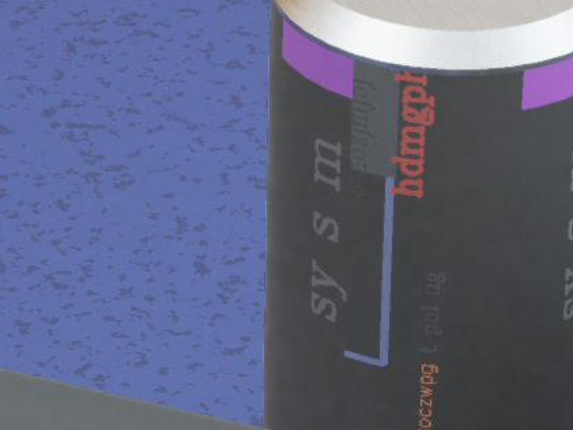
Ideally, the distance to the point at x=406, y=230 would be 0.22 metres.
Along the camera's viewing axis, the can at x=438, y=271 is 0.67 metres out.
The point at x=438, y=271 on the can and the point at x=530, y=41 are 0.04 metres apart.
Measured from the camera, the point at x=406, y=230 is 0.66 metres away.
